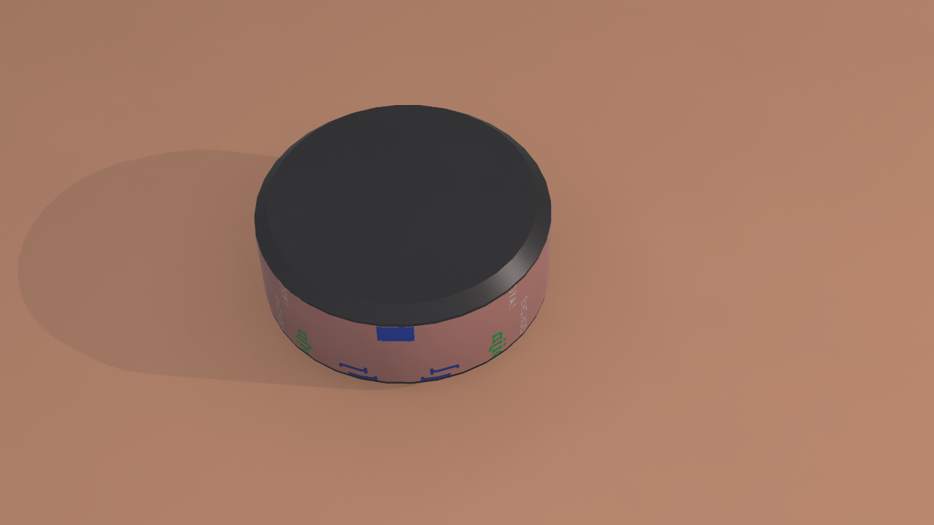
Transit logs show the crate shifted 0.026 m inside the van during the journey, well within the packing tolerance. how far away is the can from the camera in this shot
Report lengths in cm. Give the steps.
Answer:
Actual span ≈ 8.2 cm
Opposite edges: (257, 244), (549, 244)
Span in the image = 549 − 257 = 292 px
Focal length ≈ 1540 px
Depth = focal length × actual span / span in the image = 1540 × 8.2 / 292 = 43.2 cm
